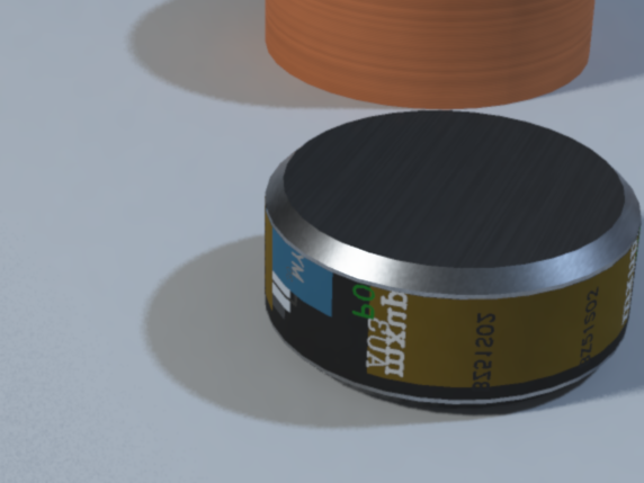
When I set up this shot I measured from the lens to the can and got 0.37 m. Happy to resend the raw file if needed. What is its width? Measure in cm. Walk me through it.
Depth: about 37.0 cm, as given
Opposite edges: (265, 259), (635, 259)
Span in pixels = 635 - 265 = 370 px
Focal length: about 1630 px
Real span = depth * span in pixels / focal length = 37.0 * 370 / 1630 = 8.4 cm
